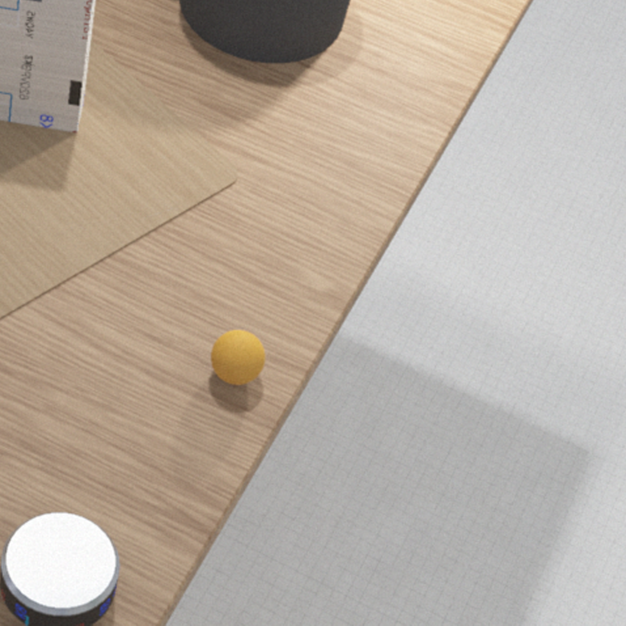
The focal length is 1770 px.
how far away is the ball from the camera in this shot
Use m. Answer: 1.4 m.
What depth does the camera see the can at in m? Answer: Somewhere near 1.26 m.
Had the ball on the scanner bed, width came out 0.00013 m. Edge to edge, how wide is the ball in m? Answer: About 0.04 m, going by the photo. Is 0.00013 m a typo?
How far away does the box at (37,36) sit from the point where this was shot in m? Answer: The depth is 1.52 m.
